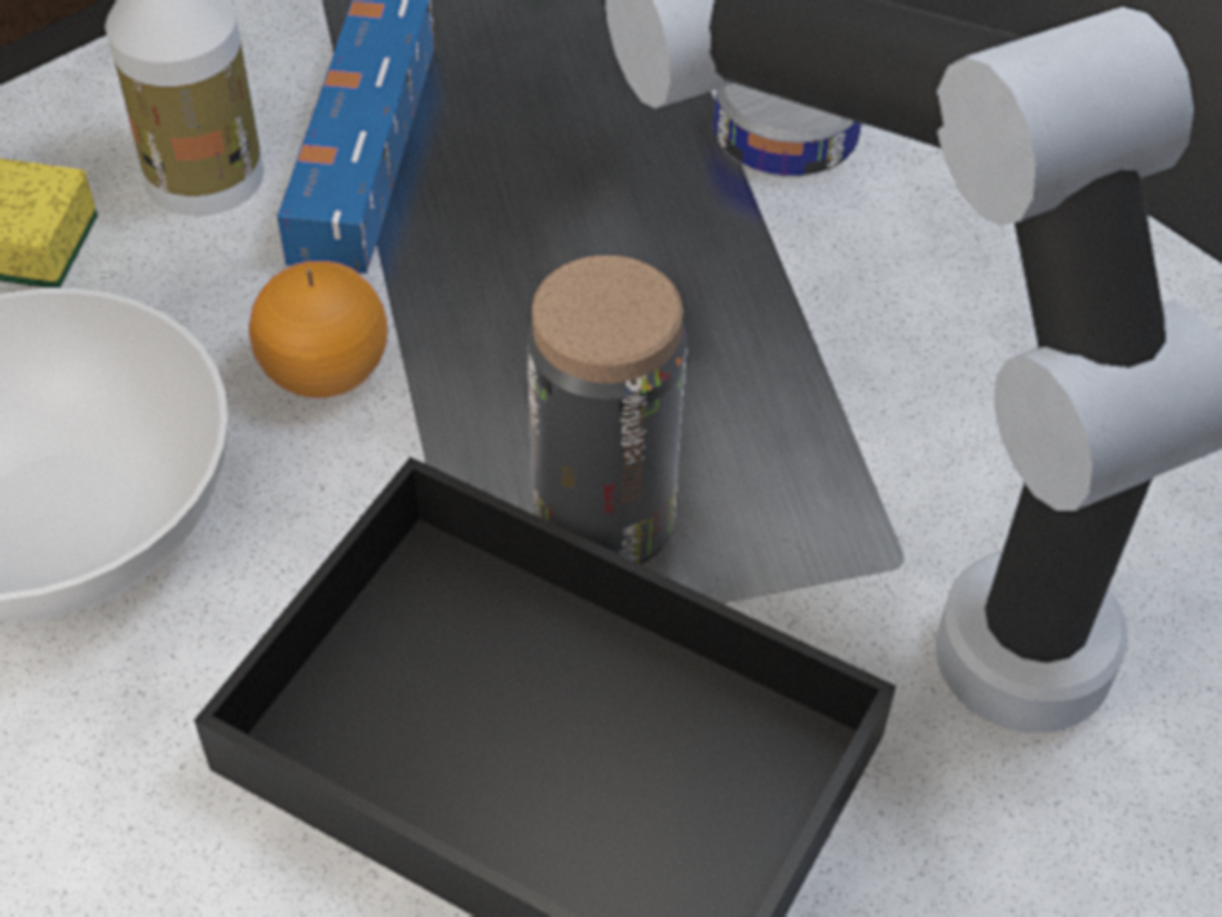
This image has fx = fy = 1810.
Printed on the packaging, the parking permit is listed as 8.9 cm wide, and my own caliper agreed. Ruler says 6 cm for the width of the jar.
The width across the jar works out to 6 cm.
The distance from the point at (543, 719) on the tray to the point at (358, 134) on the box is 33 cm.
